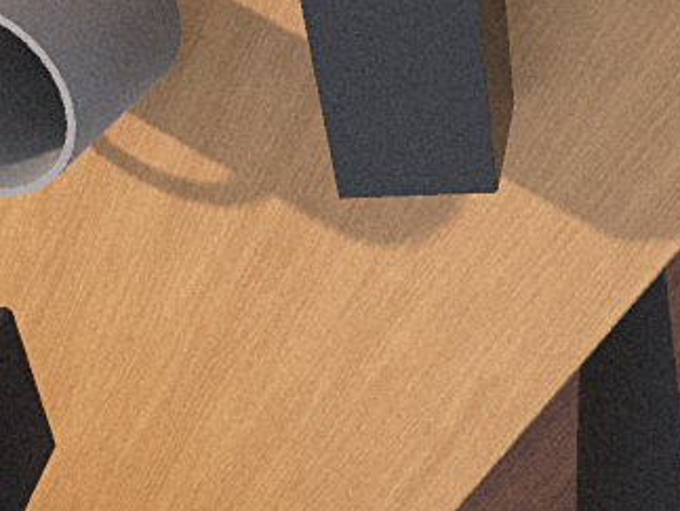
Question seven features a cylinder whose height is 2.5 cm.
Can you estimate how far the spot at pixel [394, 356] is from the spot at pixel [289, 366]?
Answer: The distance is about 5.8 cm.
